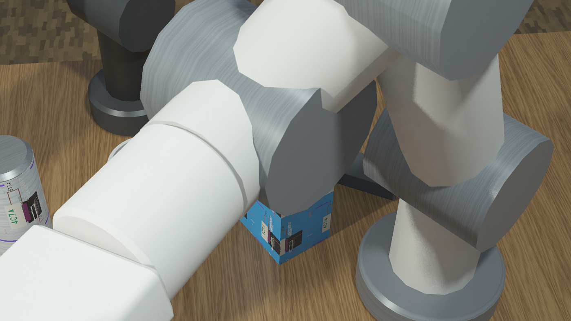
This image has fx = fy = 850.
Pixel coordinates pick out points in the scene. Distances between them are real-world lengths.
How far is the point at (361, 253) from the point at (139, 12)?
29.9 centimeters.

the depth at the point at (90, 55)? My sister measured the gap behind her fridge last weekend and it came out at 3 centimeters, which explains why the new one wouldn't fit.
233.1 centimeters.

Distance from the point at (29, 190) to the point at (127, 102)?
20.8 centimeters.

